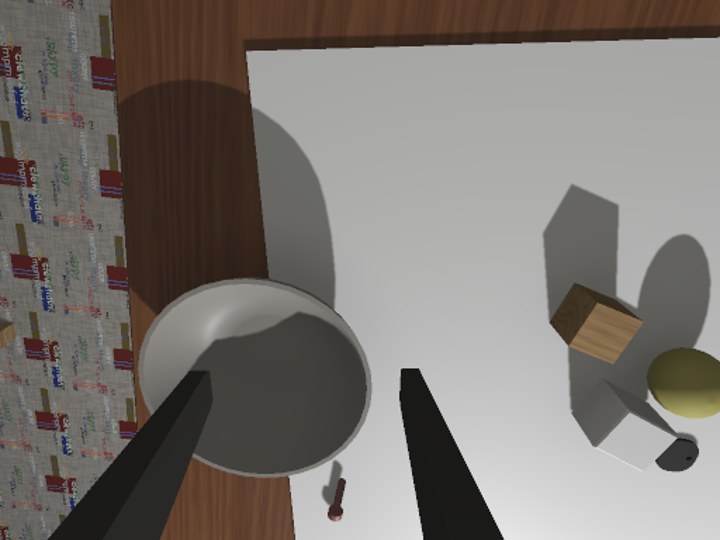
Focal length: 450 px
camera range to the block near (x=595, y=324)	0.257 m
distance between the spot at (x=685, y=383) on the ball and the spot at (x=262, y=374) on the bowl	0.261 m
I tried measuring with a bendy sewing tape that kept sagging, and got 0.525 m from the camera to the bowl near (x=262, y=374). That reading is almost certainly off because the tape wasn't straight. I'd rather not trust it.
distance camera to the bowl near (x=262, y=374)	0.304 m
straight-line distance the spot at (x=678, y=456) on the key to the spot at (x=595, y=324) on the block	0.154 m
